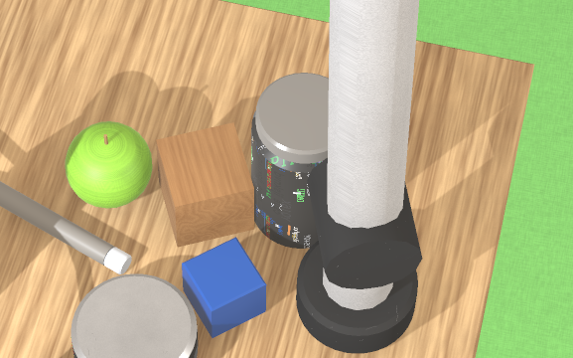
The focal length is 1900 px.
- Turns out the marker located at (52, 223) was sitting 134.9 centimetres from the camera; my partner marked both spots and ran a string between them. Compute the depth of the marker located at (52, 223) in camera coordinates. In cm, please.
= 134.9
